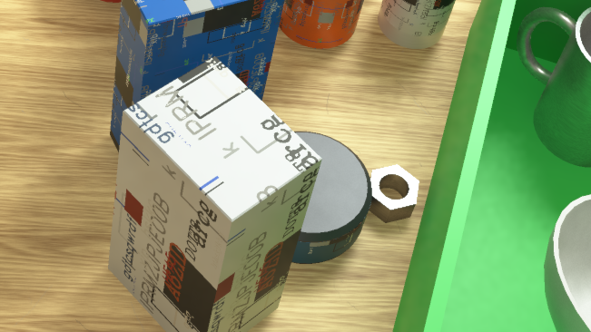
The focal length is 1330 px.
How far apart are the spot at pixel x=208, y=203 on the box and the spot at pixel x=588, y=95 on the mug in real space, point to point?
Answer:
approx 31.6 centimetres
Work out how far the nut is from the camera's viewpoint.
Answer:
Roughly 89.3 centimetres from the viewpoint.
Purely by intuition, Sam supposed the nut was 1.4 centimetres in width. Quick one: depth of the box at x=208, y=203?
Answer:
67.6 centimetres or so.
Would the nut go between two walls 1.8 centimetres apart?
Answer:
no
